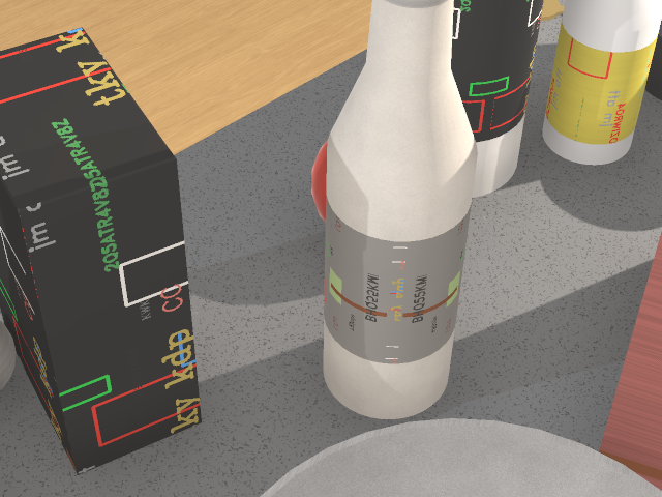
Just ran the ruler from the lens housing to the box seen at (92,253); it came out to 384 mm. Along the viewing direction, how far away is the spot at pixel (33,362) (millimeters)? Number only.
452
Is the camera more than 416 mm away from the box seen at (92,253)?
No.
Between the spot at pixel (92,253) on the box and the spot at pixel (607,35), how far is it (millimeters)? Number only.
256
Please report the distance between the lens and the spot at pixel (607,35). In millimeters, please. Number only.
528
